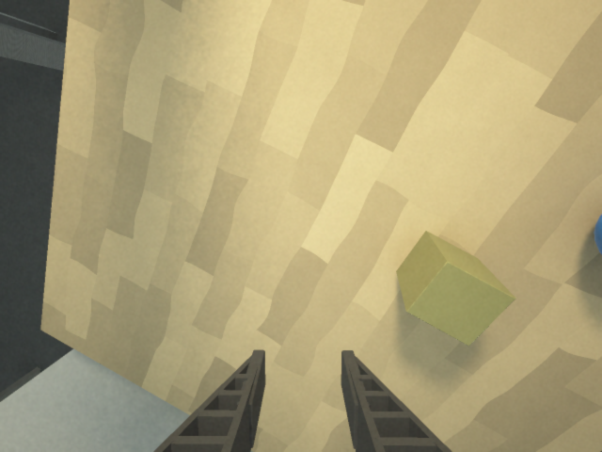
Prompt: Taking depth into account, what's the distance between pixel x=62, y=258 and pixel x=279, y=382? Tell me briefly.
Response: Measured point to point, pixel x=62, y=258 and pixel x=279, y=382 are 33 centimeters apart.

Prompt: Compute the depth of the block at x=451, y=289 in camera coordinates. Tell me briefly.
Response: The block at x=451, y=289 sits 19.2 centimeters from the camera.

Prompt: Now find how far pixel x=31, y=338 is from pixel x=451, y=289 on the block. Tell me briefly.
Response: Taking depth into account, pixel x=451, y=289 on the block and pixel x=31, y=338 are 290.3 centimeters apart.

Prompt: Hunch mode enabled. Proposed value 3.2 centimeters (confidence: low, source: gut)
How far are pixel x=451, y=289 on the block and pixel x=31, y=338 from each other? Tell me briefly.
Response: The vector from pixel x=451, y=289 on the block to pixel x=31, y=338 has a length of 290.3 centimeters.

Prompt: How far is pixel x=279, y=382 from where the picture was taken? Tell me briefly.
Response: Pixel x=279, y=382 sits 34.5 centimeters from the camera.

